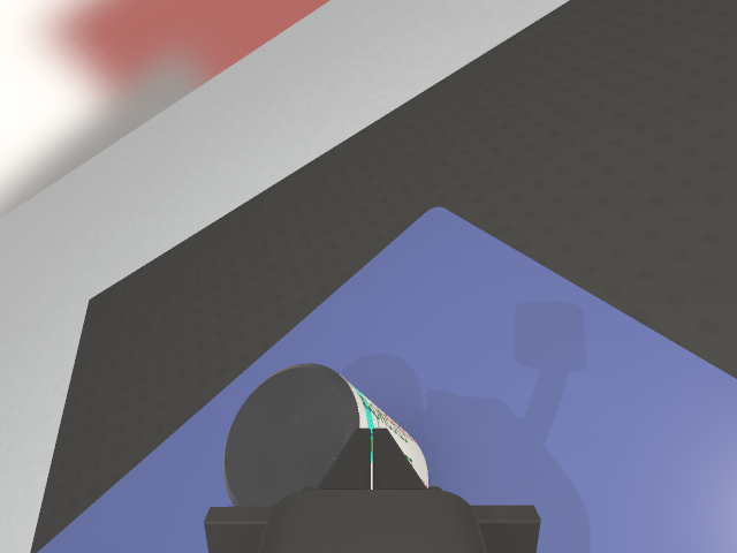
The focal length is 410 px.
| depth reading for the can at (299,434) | 0.187 m. |
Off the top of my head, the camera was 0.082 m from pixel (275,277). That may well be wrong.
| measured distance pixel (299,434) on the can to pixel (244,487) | 0.033 m. |
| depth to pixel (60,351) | 2.294 m. |
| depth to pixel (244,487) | 0.183 m. |
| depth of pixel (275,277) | 0.437 m. |
